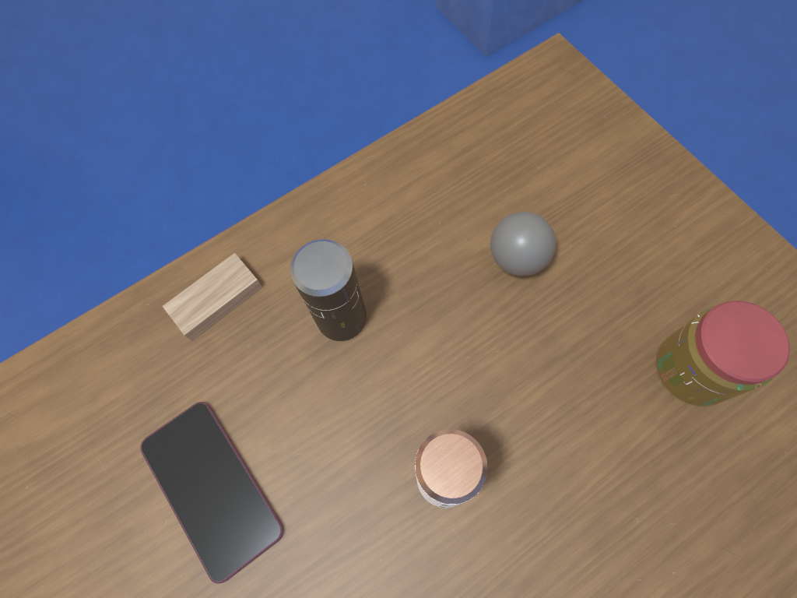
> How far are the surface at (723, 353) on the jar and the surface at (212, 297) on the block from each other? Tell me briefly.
Estimated: 48.2 centimeters.
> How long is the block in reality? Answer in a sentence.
It comes to about 9.2 centimeters.
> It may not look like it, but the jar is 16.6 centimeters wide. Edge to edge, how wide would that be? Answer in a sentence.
That's given as 16.6 centimeters.
